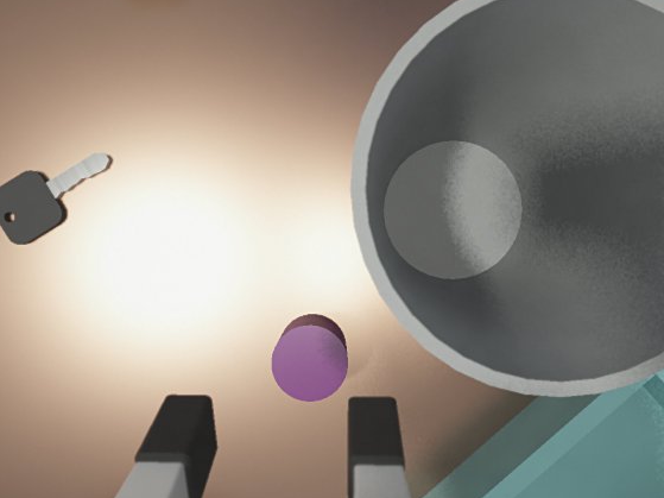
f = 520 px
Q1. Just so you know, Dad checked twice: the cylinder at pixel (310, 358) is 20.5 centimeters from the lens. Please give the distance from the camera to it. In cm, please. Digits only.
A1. 20.5

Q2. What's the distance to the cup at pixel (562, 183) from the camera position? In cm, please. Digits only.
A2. 19.5

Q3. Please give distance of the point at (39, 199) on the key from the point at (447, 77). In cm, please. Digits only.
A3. 18.4

